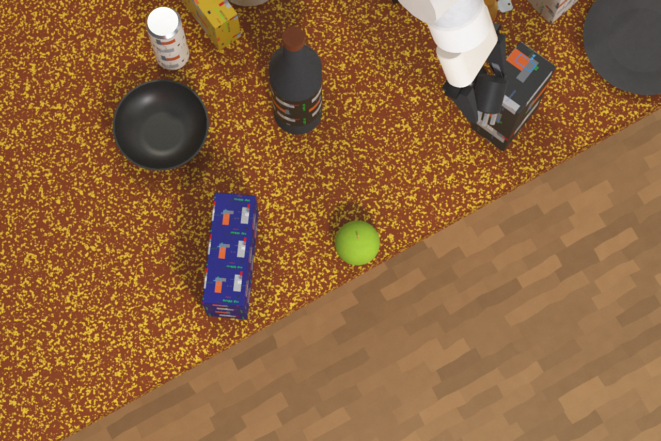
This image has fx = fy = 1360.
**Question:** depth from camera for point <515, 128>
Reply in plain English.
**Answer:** Approximately 2.02 m.

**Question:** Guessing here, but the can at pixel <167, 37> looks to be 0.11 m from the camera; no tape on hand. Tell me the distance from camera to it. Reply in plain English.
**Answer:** It's 2.01 m away.

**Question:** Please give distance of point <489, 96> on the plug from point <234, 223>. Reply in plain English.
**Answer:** Approximately 0.45 m.

